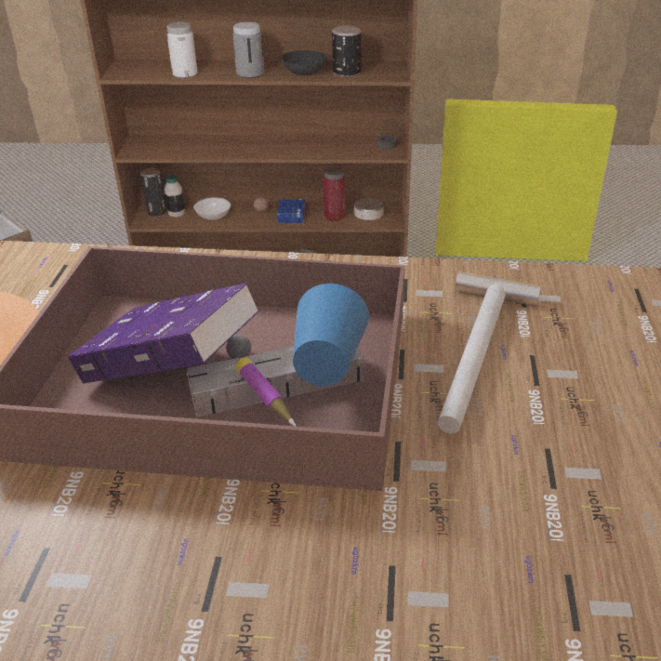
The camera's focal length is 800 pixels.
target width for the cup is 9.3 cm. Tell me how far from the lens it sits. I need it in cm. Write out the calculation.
Physical span ≈ 7.0 cm
Edges: (296, 331), (362, 337)
Span in pixels = √((362 - 296)² + (337 - 331)²) = 66 px
Depth = focal length · physical span / span in pixels = 800 · 7.0 / 66 = 84.8 cm
